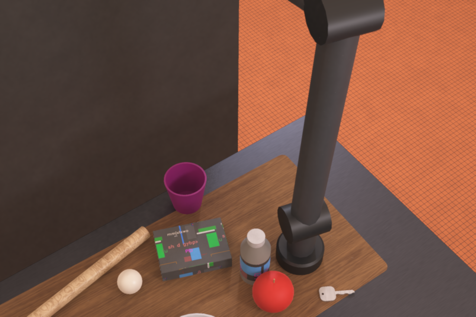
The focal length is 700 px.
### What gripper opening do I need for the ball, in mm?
42 mm

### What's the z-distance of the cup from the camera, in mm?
1345 mm

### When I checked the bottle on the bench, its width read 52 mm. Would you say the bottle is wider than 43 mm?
Yep

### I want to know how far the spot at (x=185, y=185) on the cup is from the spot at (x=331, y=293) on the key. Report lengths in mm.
360 mm

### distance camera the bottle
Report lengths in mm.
1214 mm

